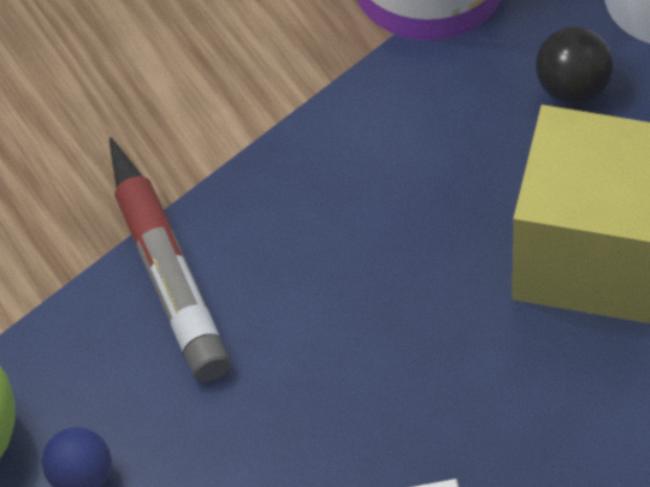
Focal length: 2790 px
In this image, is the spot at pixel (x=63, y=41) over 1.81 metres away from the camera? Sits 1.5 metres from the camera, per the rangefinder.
Nope.
